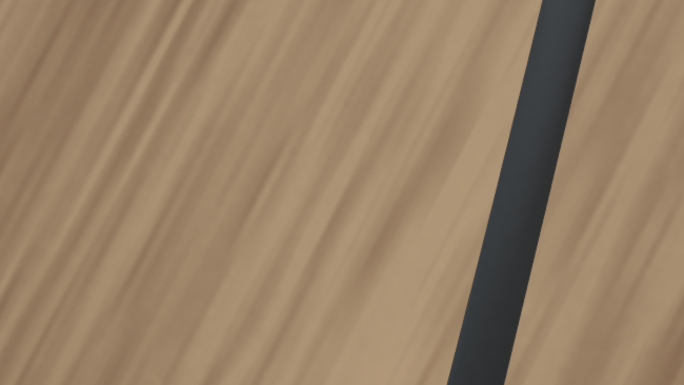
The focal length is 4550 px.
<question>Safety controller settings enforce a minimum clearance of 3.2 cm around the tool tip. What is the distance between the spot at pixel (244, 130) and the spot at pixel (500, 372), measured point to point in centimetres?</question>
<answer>roughly 25 cm</answer>
